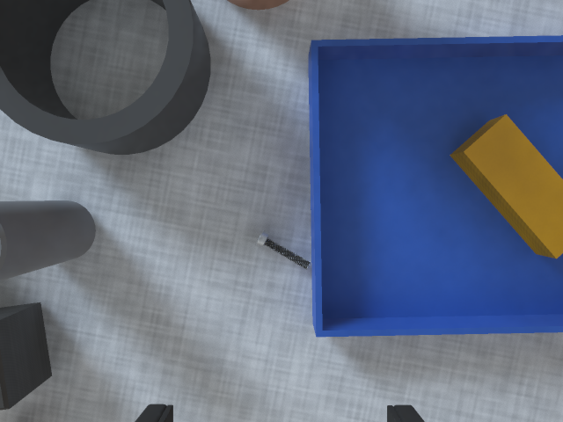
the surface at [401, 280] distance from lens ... 24 centimetres
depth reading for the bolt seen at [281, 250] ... 23.6 centimetres
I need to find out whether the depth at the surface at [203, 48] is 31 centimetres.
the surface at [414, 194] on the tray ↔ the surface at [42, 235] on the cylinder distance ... 18.1 centimetres
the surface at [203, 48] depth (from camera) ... 21.7 centimetres
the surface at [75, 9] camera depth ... 23.8 centimetres
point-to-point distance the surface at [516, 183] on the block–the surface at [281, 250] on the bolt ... 12.3 centimetres
